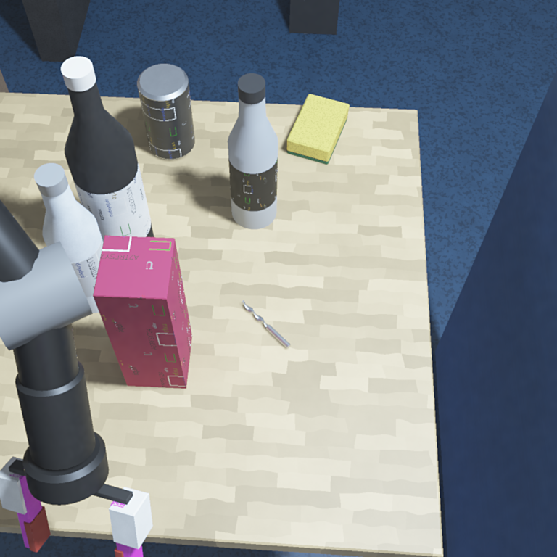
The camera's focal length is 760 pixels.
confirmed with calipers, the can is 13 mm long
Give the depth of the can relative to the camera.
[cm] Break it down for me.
13 mm can't be right, so I'll go by the picture.
True span: about 13.0 cm
Endpoints: (159, 64), (177, 158)
Span in pixels = sqrt((177 - 159)^2 + (158 - 64)^2) = 96 px
Distance from the camera = focal length * true span / span in pixels = 760 * 13.0 / 96 = 102.9 cm
